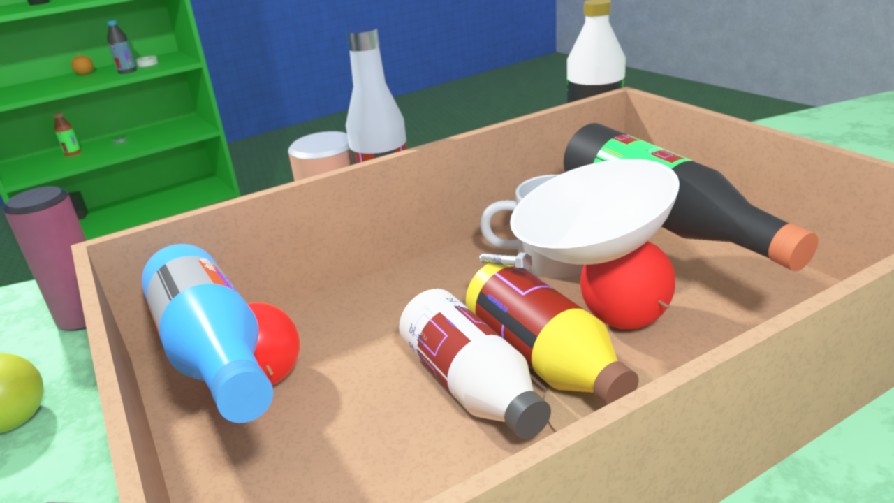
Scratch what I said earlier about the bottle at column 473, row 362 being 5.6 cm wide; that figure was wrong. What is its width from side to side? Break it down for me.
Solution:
Distance ≈ 49.2 cm
Edges: (450, 391), (503, 339)
Span in pixels = √((503 - 450)² + (391 - 339)²) = 74 px
Focal length ≈ 680 px
Actual span = distance × span in pixels / focal length = 49.2 × 74 / 680 = 5.4 cm
